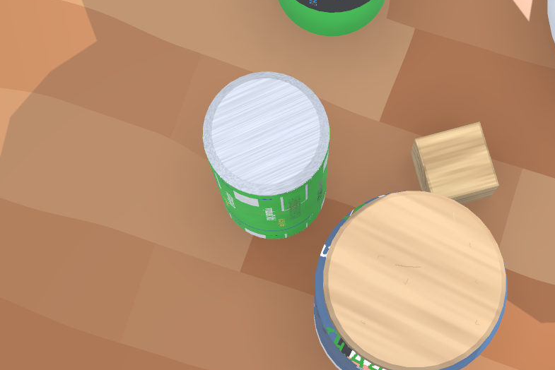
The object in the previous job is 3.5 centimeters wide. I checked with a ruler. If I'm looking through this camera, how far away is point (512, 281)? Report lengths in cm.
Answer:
67 centimeters
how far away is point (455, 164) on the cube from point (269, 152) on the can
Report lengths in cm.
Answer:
13.5 centimeters
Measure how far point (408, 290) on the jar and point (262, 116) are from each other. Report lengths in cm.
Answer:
9.5 centimeters
